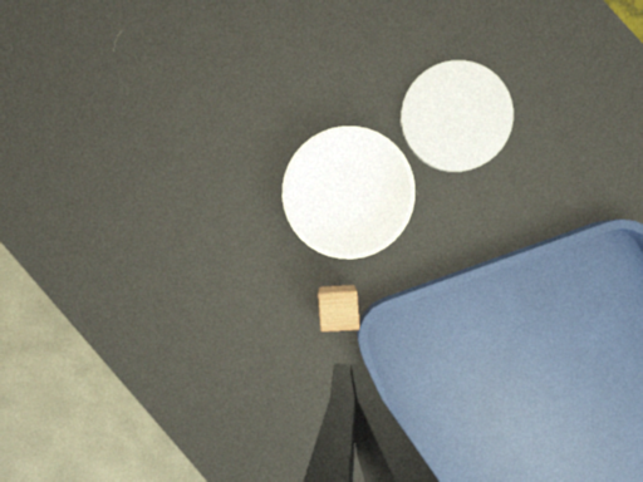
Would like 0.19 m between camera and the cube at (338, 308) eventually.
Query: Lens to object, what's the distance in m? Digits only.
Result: 0.237
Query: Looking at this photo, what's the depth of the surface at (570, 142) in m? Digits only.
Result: 0.258
